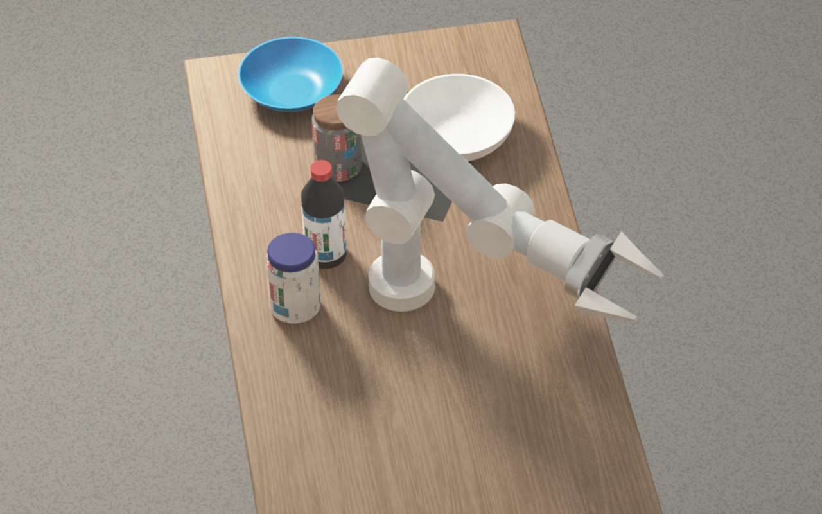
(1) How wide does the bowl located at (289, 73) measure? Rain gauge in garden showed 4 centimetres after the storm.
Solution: roughly 16 centimetres
